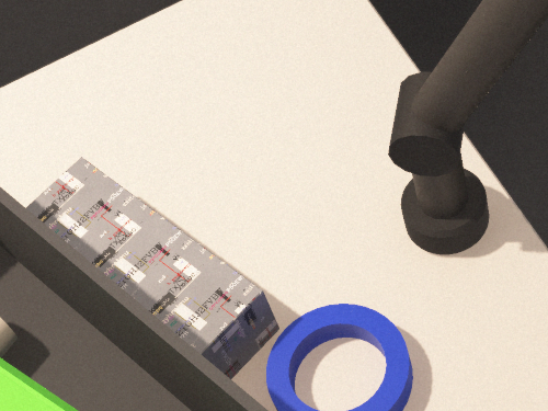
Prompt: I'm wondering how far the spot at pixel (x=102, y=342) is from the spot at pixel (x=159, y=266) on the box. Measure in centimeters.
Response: About 9.3 centimetres.

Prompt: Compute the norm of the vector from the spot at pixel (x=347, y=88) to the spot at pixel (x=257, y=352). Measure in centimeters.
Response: About 26.7 centimetres.

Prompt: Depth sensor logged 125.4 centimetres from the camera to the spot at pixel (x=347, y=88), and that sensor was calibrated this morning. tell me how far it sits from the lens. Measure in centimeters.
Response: 125.4 centimetres.

